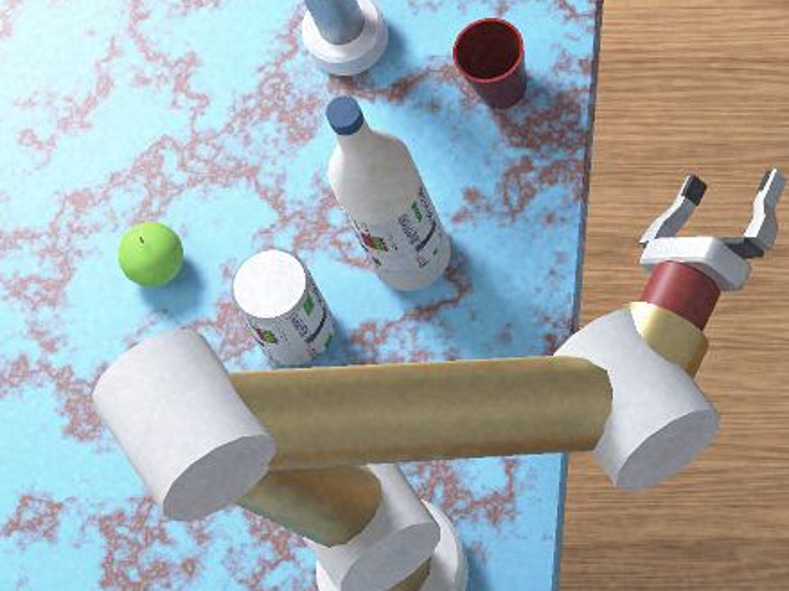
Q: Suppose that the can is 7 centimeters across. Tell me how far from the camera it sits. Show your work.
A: True size = 7.0 cm (from the question)
Edge pixels: (248, 328), (317, 286)
Size in pixels = √((317 − 248)² + (328 − 286)²) = 81 px
Focal length ≈ 3610 px
Depth = focal length × true size / size in pixels = 3610 × 7.0 / 81 = 312.0 cm
